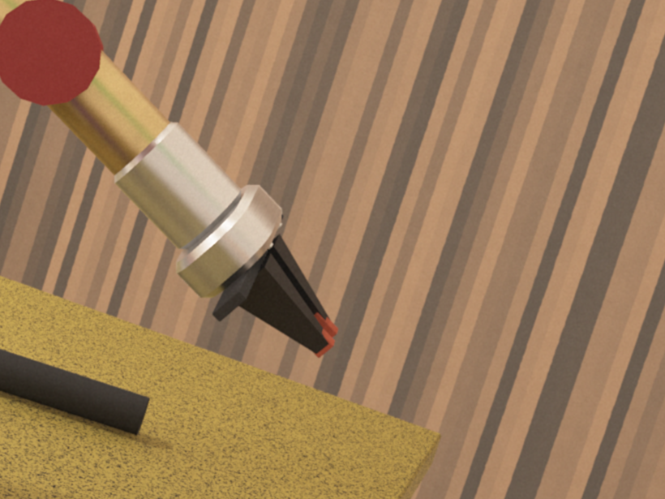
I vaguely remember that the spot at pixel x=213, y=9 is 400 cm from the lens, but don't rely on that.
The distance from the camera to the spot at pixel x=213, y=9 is 359 cm.
